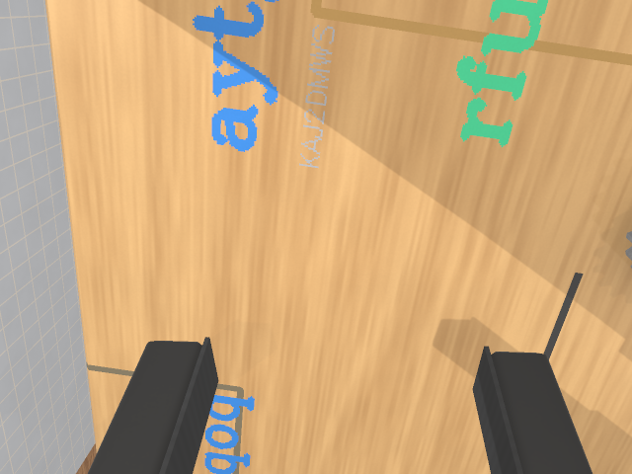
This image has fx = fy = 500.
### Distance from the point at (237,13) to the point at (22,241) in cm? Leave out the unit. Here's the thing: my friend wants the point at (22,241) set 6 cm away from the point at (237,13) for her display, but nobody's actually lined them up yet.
55.6

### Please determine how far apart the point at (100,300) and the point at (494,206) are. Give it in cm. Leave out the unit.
17.4

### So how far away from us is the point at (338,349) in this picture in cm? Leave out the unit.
22.5

